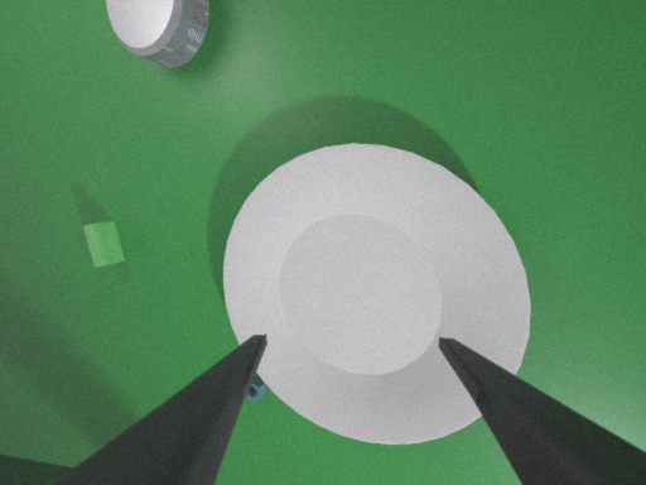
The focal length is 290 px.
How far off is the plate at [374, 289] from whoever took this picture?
The camera is 232 mm from the plate at [374, 289].
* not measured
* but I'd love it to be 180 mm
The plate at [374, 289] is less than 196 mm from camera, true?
no
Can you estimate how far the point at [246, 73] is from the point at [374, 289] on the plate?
Looks like 210 mm.
